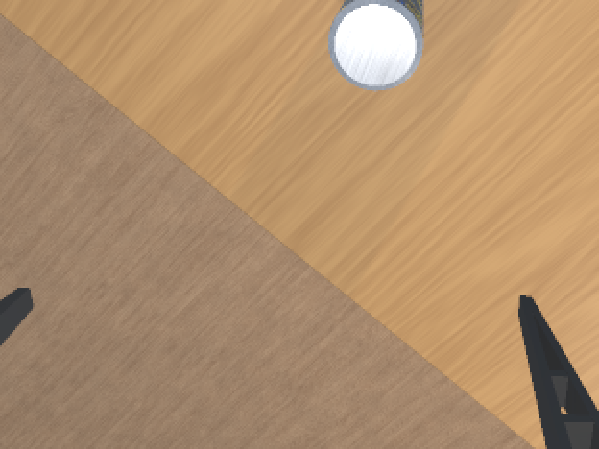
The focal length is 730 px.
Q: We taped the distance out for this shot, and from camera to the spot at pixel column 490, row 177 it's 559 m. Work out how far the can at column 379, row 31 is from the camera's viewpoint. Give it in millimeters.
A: The camera is 391 millimetres from the can at column 379, row 31.
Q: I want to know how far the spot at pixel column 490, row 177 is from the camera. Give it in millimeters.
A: That 559 m doesn't fit this picture. I'd estimate 559 millimetres.
